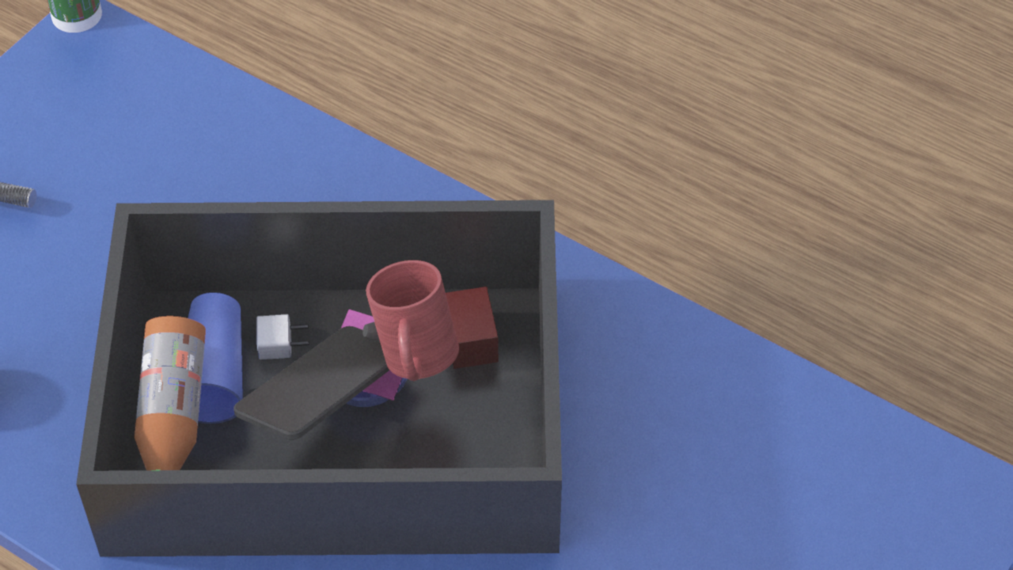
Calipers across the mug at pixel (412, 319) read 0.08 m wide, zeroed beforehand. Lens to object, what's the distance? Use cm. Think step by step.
Physical size = 8.0 cm (from the question)
Endpoints: (377, 329), (448, 309)
Size in the image = sqrt((448 - 377)^2 + (329 - 309)^2) = 74 px
Focal length ≈ 2010 px
Depth = focal length * physical size / size in the image = 2010 * 8.0 / 74 = 217.3 cm
